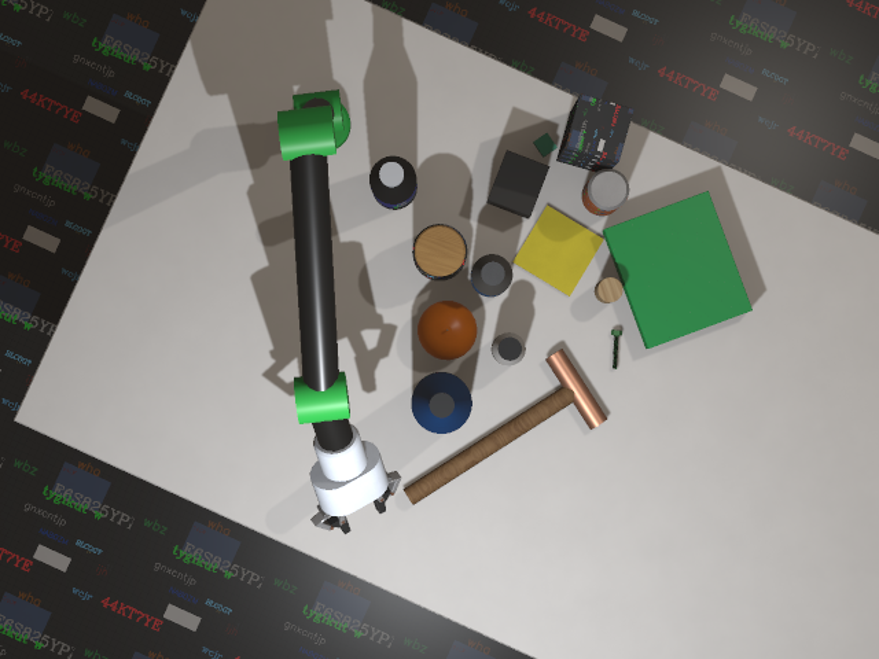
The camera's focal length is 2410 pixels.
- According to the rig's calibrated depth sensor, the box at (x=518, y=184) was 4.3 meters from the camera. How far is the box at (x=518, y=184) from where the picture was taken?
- 4.3 meters
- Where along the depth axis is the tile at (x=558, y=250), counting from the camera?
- about 4.39 meters
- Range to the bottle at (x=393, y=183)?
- about 4.07 meters
